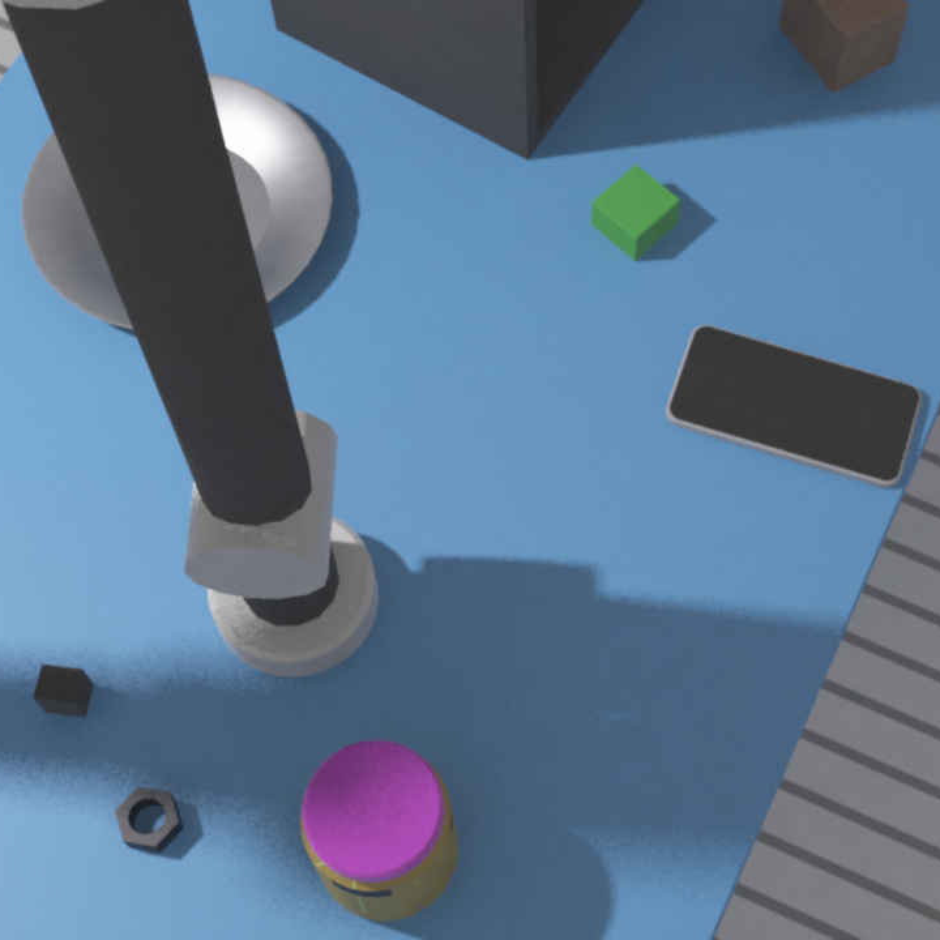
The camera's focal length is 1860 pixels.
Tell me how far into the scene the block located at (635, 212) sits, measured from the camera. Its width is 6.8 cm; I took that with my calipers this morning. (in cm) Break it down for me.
Physical size = 6.8 cm (from the question)
Opposite edges: (607, 236), (663, 187)
Size in pixels = sqrt((663 - 607)^2 + (236 - 187)^2) = 74 px
Distance = focal length * physical size / size in pixels = 1860 * 6.8 / 74 = 170.9 cm
